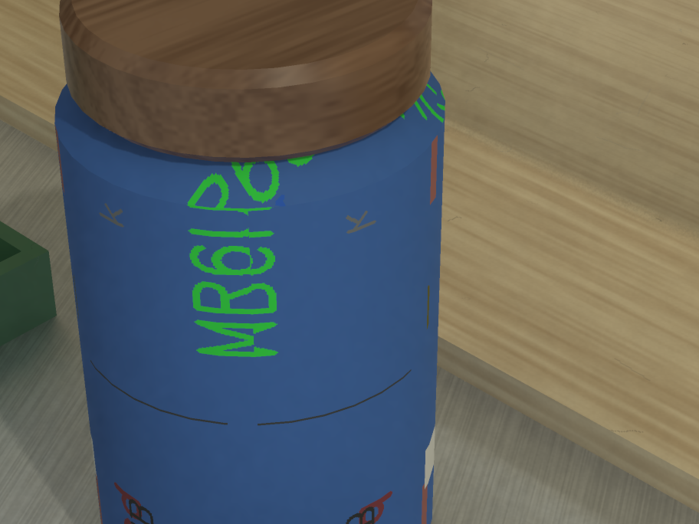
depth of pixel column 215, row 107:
24 centimeters
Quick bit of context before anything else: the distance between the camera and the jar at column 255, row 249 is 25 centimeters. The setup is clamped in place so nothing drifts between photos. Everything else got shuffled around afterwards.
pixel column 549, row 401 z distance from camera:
34.2 centimeters
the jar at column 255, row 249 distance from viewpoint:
25 centimeters
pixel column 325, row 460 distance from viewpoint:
27.6 centimeters
